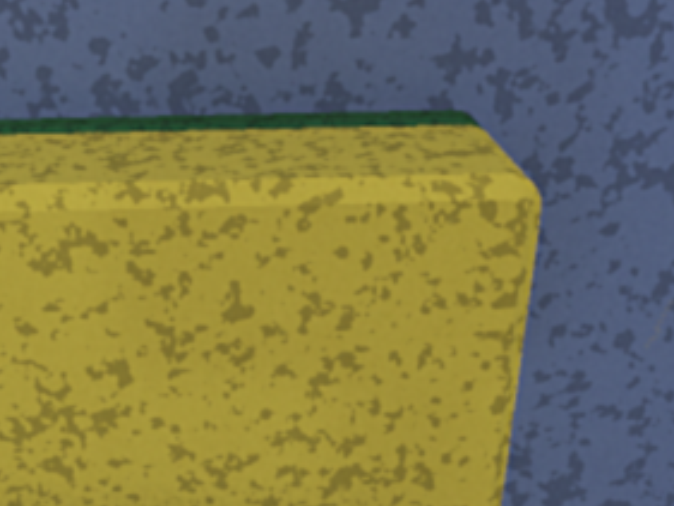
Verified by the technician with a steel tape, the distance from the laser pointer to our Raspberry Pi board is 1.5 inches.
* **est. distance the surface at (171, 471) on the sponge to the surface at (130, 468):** 0.2 inches
